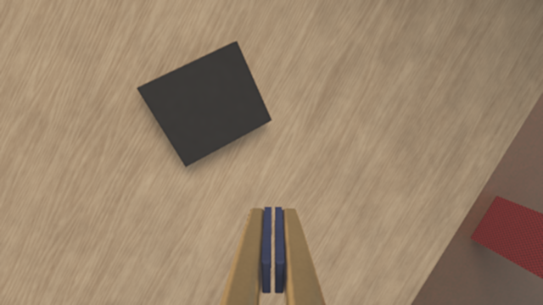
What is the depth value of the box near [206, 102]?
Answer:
The depth is 12 inches.
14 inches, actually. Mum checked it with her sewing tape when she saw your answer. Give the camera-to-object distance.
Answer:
According to the information above, 14 inches.
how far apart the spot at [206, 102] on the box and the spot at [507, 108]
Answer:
It comes to 23 inches.
